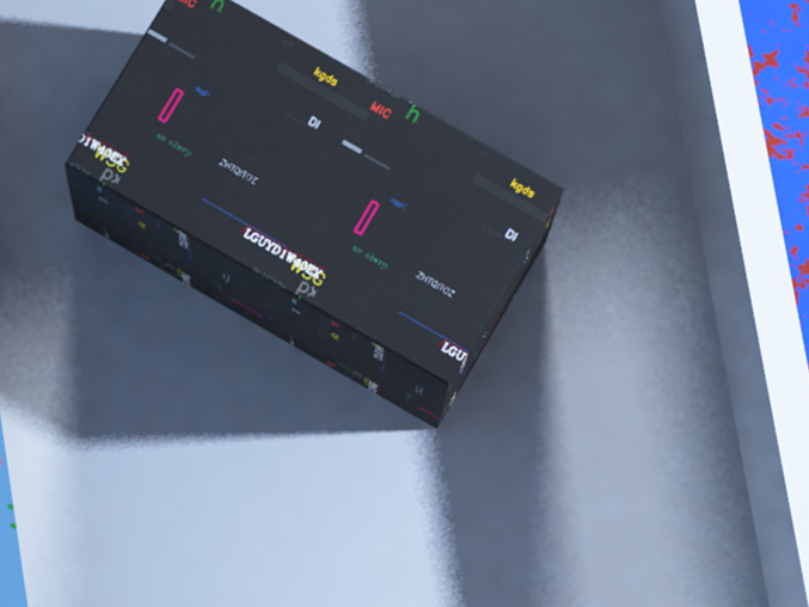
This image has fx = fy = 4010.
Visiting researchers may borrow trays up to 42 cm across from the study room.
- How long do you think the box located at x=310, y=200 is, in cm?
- 12.5 cm
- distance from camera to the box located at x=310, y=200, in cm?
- 110.6 cm
